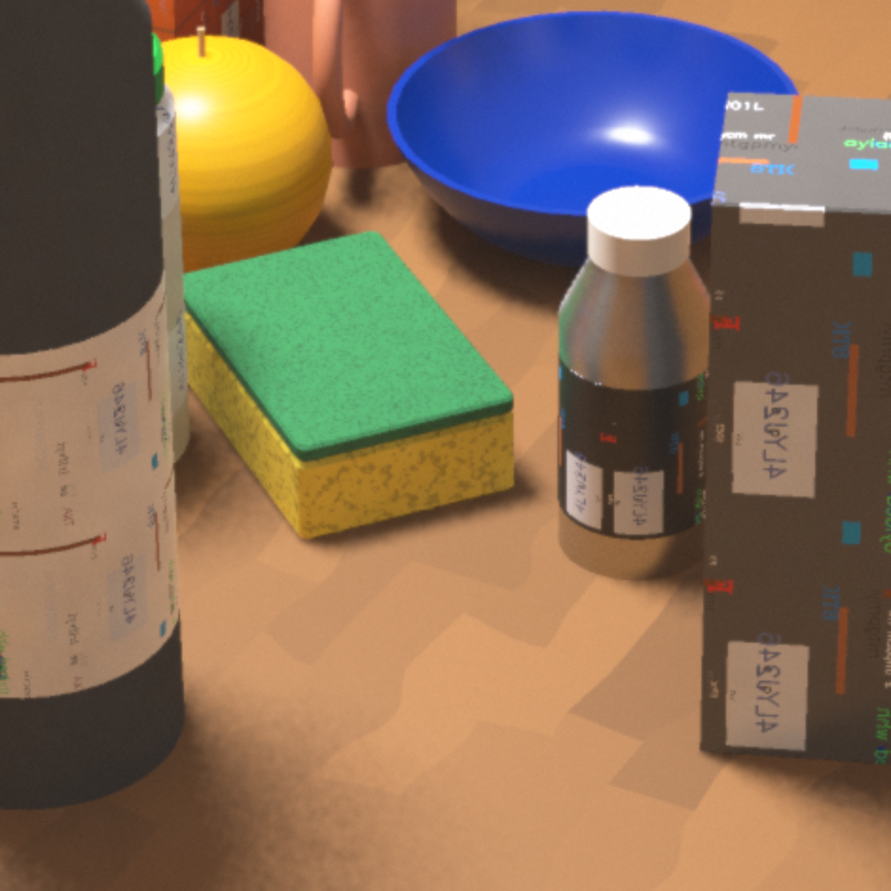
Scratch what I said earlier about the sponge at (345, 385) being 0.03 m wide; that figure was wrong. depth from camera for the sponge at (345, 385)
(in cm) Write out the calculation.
True size ≈ 9.0 cm
Endpoints: (211, 414), (477, 352)
Apparent size = √((477 − 211)² + (414 − 352)²) = 273 px
Focal length ≈ 5070 px
Distance = focal length × true size / apparent size = 5070 × 9.0 / 273 = 167.1 cm
